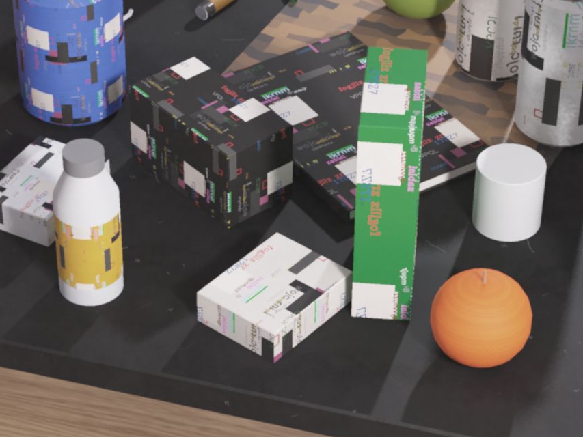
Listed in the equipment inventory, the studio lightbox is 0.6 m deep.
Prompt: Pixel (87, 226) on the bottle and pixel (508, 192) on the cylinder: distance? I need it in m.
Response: 0.32

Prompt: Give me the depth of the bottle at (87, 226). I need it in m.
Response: 1.5

